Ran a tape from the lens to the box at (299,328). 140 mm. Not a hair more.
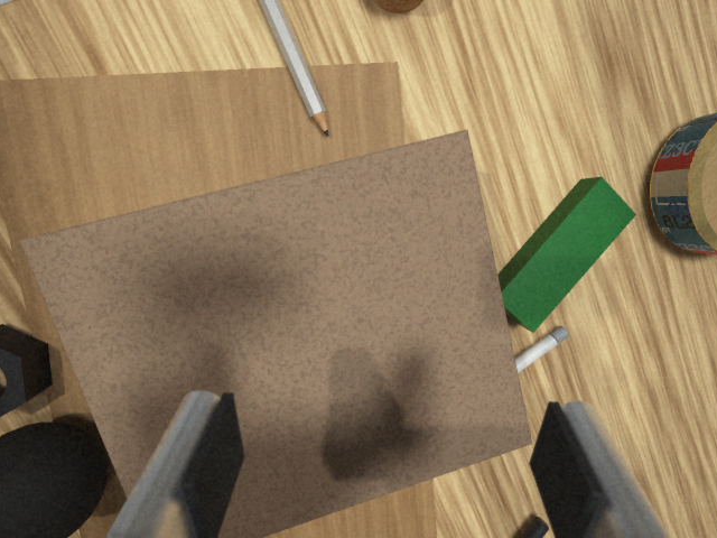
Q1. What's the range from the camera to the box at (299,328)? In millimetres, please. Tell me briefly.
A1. 140 mm.

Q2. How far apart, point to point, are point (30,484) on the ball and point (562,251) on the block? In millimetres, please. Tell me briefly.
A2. I get 246 mm.

